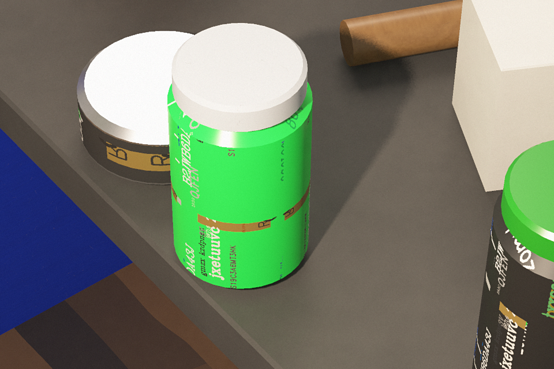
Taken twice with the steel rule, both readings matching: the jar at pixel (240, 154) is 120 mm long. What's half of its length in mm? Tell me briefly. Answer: That comes to 60 millimetres.
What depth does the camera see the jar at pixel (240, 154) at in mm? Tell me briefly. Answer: In camera coordinates, the jar at pixel (240, 154) has a depth of 720 millimetres.
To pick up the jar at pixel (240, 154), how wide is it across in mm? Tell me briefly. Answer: The jar at pixel (240, 154) measures 61 millimetres across.
